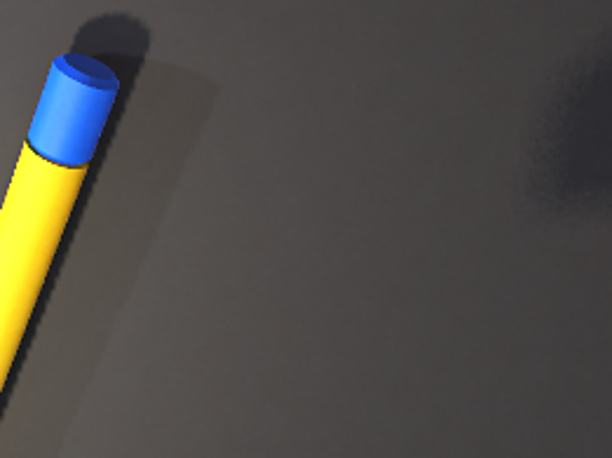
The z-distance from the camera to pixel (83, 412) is 16 centimetres.
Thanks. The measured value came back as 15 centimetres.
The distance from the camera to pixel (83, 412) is 15 centimetres.
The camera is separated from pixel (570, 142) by 13 centimetres.
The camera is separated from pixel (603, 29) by 13 centimetres.
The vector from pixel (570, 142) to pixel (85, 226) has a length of 7 centimetres.
